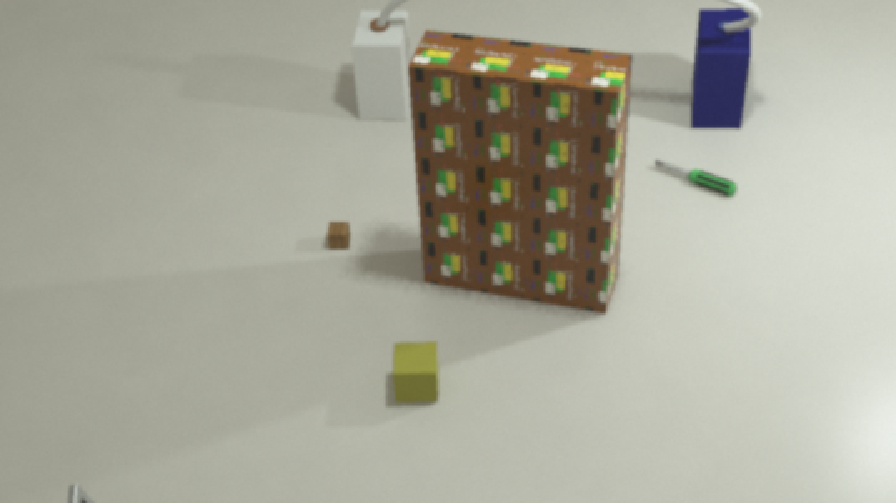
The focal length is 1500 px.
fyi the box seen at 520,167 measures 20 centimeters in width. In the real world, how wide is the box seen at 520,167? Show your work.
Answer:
True size ≈ 20.0 cm (given)
No estimate is needed, so the answer is 20.0 cm.
